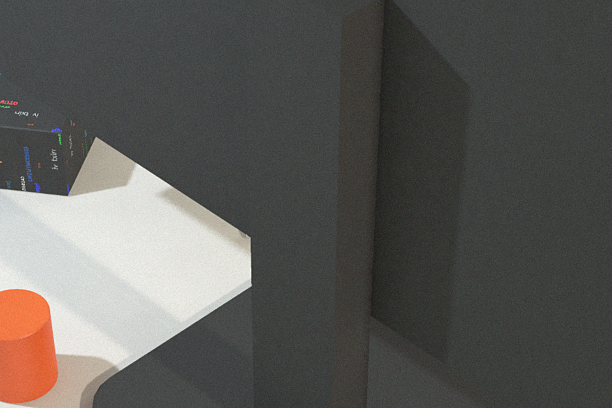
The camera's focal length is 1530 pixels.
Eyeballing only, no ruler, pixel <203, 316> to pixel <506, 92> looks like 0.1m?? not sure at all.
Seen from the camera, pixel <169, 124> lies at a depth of 0.77m.
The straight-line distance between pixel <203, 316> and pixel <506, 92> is 0.34m.
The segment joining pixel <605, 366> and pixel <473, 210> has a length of 0.08m.
